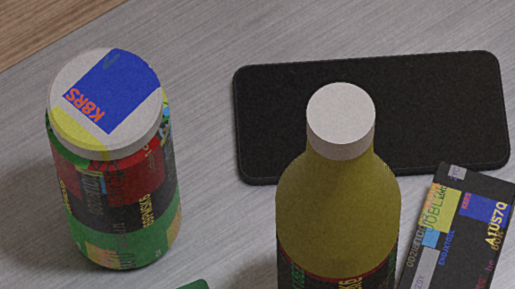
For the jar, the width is 6 cm.
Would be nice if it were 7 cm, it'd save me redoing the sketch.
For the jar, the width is 6 cm.
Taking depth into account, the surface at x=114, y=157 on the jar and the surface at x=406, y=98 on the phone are 22 cm apart.
